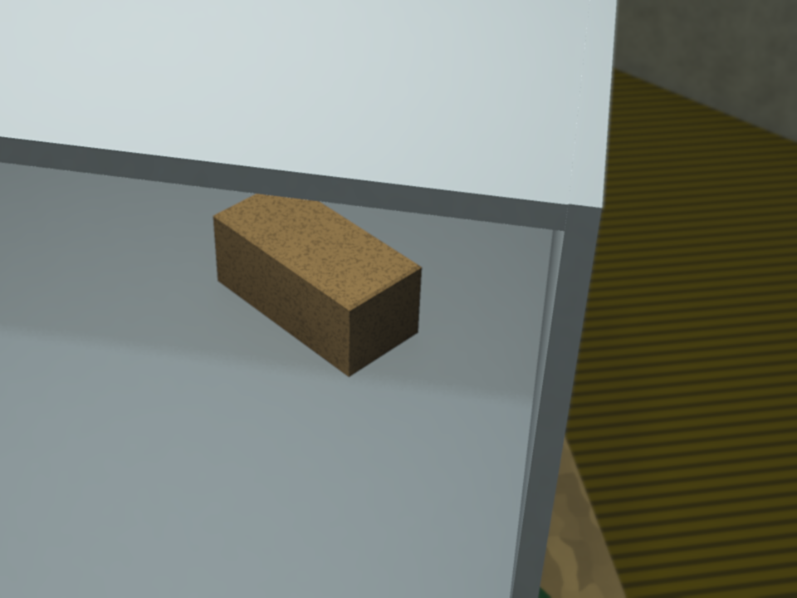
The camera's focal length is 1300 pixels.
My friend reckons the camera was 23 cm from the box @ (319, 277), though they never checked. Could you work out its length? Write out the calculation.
Distance from the camera ≈ 39.4 cm
Edges: (229, 207), (408, 339)
Span in pixels = √((408 − 229)² + (339 − 207)²) = 222 px
Physical span = distance from the camera × span in pixels / focal length = 39.4 × 222 / 1300 = 6.7 cm
